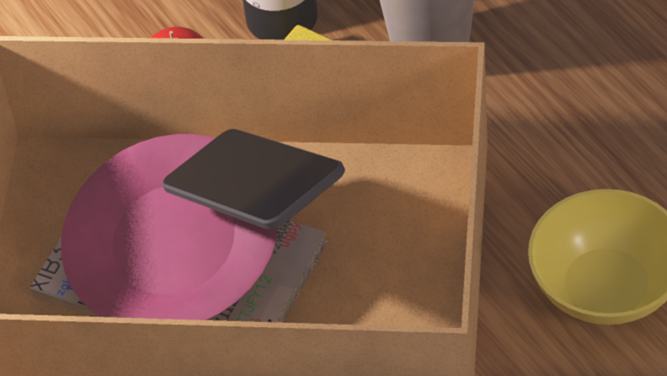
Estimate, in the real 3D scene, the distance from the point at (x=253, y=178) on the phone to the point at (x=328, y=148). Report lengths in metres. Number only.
0.15
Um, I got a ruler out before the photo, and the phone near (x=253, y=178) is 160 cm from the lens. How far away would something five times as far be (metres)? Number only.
8
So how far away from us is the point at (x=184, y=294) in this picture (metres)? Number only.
1.64
